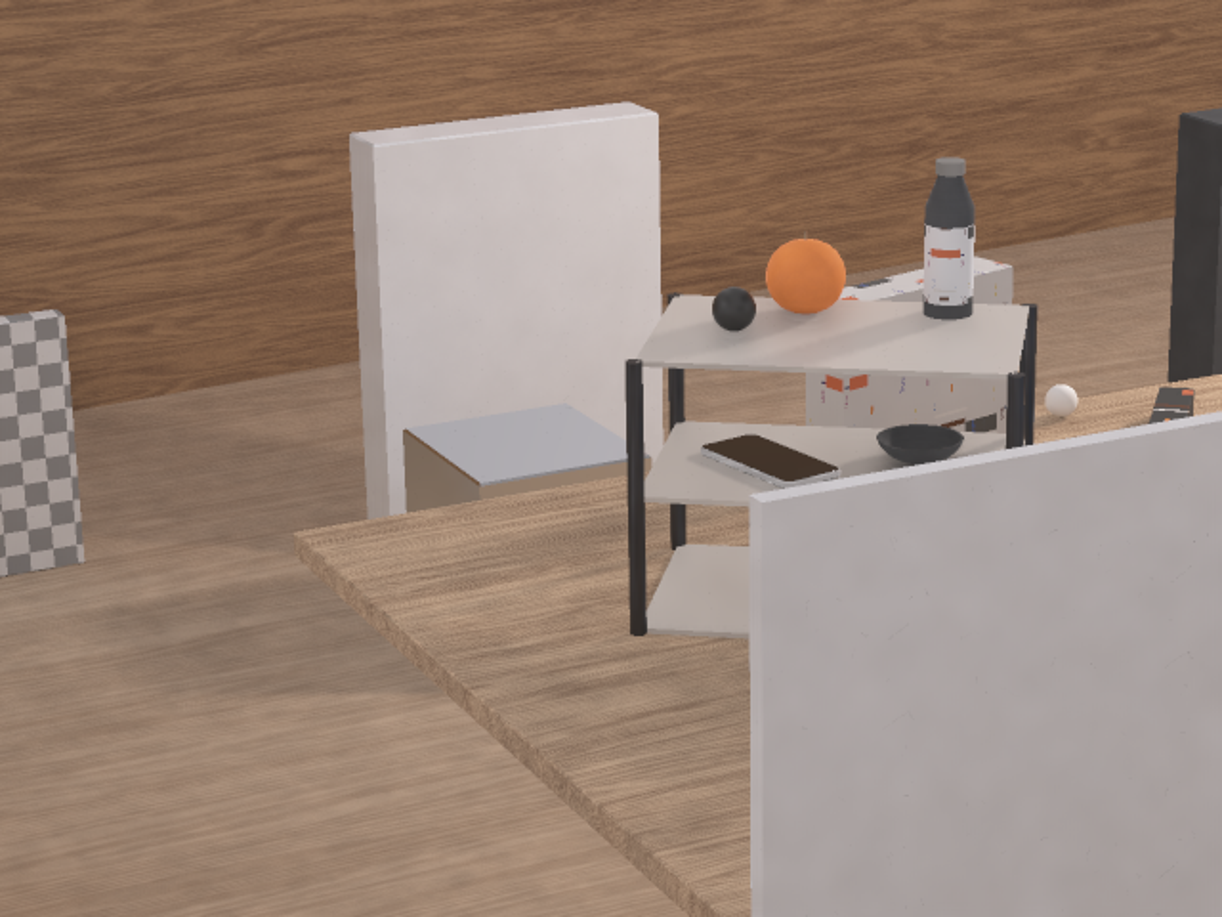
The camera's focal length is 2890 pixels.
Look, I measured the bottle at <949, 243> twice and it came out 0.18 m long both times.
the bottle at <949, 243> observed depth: 3.21 m
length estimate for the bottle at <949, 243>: 0.18 m
